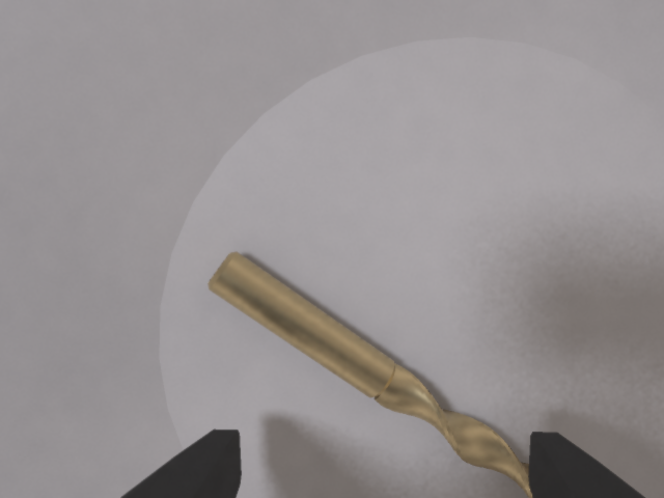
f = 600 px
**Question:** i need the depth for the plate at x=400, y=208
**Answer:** 13.4cm

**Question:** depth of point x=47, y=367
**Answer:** 12.9cm

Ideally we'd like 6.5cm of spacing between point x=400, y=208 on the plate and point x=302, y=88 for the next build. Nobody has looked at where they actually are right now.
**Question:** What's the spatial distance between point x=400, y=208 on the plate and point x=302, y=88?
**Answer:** 3.3cm

